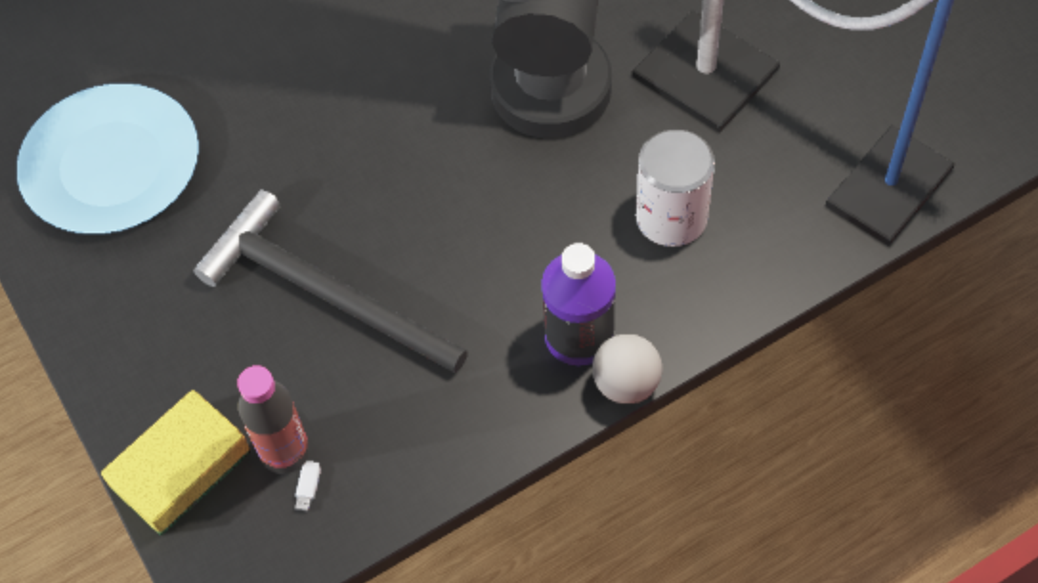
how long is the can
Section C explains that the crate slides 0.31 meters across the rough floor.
0.12 meters.
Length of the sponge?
0.11 meters.
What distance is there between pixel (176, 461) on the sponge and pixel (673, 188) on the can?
0.53 meters.
